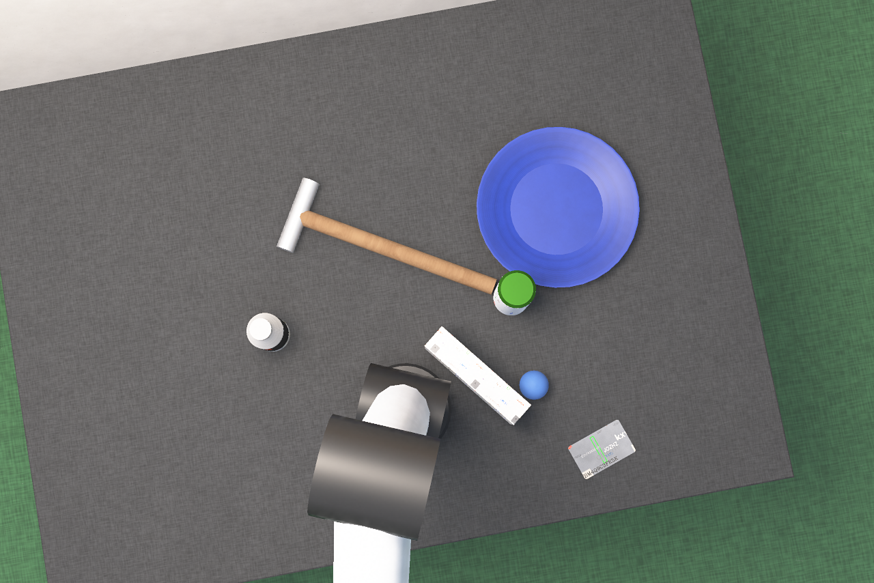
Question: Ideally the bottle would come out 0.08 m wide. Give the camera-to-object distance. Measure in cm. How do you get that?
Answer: True size ≈ 5.0 cm
Endpoints: (260, 348), (276, 316)
Size in pixels = √((276 − 260)² + (348 − 316)²) = 36 px
Focal length ≈ 1150 px
Distance from the camera = focal length × true size ÷ size in pixels = 1150 × 5.0 ÷ 36 = 159.7 cm
